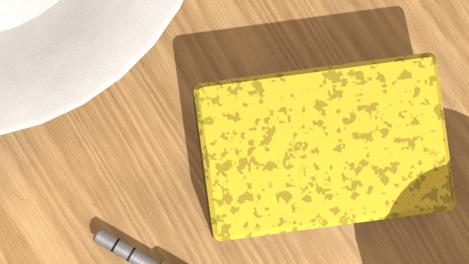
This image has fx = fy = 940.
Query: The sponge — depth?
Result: 36.2cm or so.
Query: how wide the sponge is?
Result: My estimate is 6.1cm.
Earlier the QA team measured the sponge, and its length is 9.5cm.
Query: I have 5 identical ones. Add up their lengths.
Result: That comes to 47.5cm.
